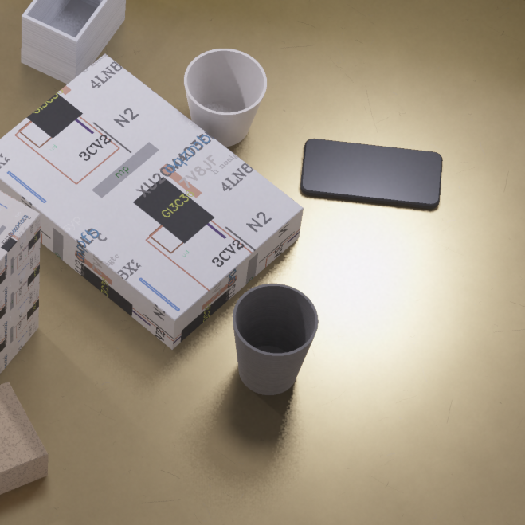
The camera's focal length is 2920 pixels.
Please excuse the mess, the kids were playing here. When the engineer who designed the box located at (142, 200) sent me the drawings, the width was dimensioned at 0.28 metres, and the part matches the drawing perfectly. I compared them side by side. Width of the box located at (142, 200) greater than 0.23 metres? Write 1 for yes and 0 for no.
1
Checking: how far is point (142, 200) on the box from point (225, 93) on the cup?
0.27 metres
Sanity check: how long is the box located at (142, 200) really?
0.4 metres
